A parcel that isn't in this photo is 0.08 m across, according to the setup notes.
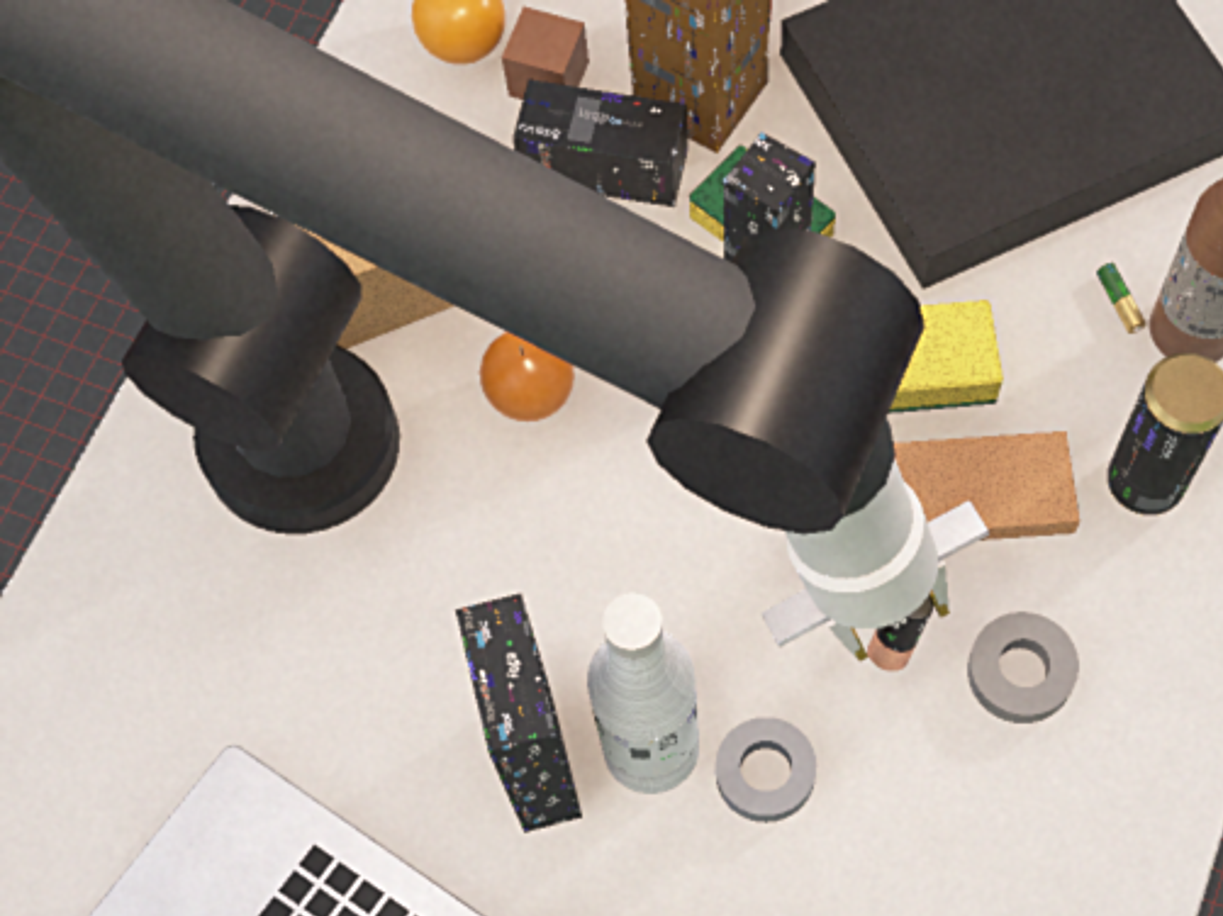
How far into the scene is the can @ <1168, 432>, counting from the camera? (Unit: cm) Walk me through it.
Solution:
True size ≈ 5.0 cm
Edge pixels: (1132, 414), (1204, 454)
Apparent size = √((1204 - 1132)² + (454 - 414)²) = 82 px
Focal length ≈ 1900 px
Depth = focal length × true size / apparent size = 1900 × 5.0 / 82 = 115.9 cm
